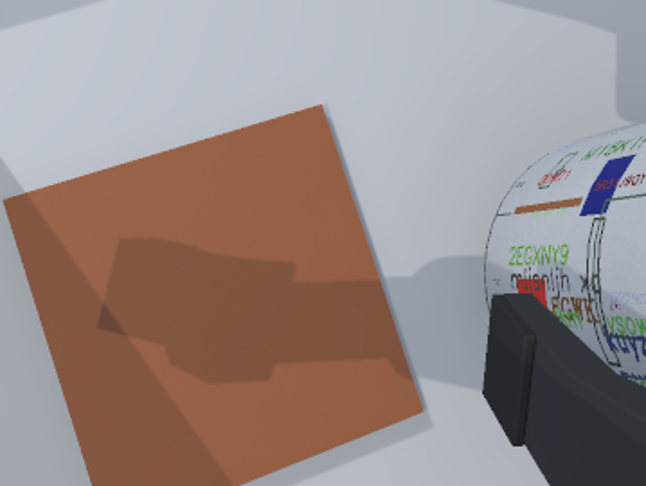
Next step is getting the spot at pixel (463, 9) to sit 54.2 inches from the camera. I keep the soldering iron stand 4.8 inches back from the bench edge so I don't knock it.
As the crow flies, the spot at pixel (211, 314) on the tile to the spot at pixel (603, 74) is 5 inches.
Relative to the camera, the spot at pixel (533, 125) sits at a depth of 8.7 inches.
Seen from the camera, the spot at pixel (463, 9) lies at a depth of 8.6 inches.
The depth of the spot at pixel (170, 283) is 7.5 inches.
